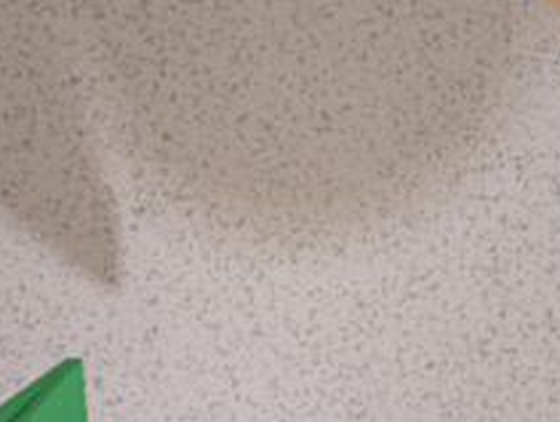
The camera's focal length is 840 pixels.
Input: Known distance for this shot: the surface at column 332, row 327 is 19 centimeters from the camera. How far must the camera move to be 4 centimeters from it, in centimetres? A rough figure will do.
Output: 15
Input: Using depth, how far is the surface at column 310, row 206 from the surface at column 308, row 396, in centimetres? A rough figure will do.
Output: 4
